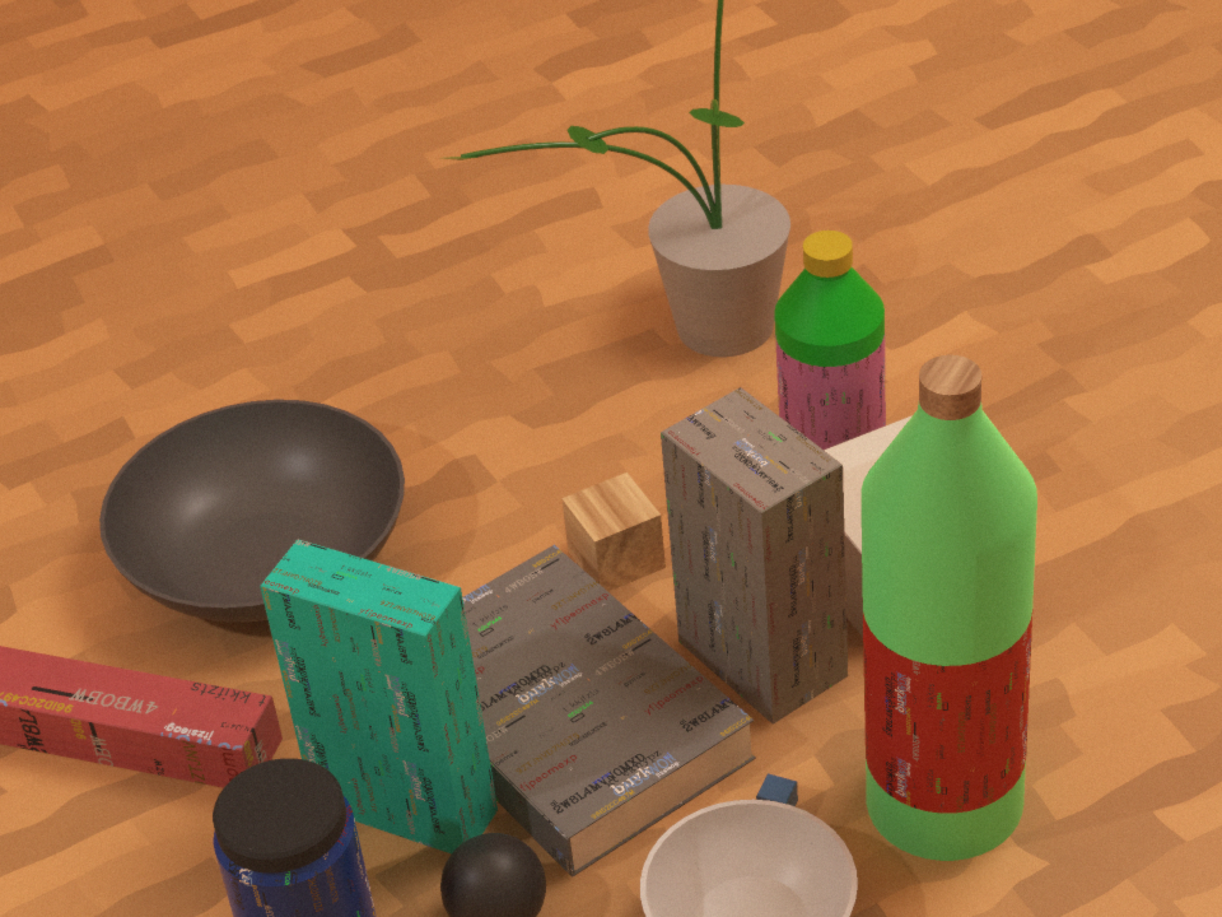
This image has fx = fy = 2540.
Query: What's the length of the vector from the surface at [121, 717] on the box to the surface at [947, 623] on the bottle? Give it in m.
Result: 0.5m
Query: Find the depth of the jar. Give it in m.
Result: 1.28m
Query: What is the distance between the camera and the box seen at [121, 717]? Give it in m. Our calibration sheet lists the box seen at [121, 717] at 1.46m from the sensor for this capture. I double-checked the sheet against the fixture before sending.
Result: 1.46m
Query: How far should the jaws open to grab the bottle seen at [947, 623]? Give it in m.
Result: 0.08m
